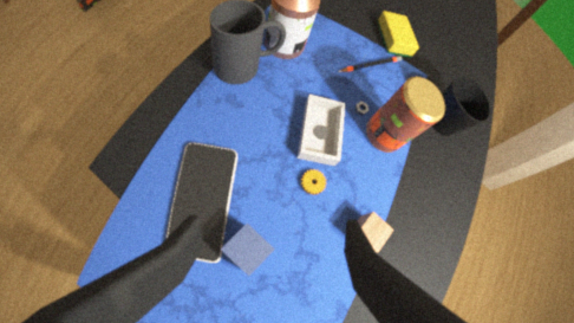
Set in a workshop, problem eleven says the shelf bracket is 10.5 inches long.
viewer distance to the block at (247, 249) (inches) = 11.7
